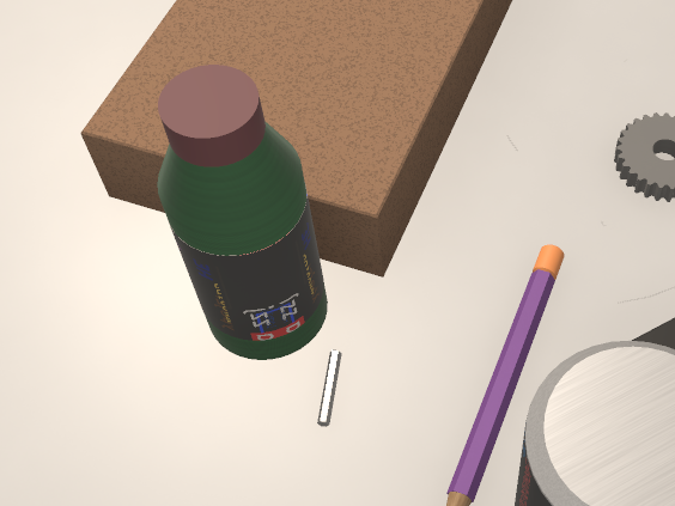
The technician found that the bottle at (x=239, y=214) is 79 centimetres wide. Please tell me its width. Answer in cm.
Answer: That 79 centimetres doesn't fit this picture. I'd estimate 4.6 centimetres.
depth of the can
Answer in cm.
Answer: 22.9 centimetres.
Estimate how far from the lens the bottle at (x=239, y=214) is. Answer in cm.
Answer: 32.6 centimetres.
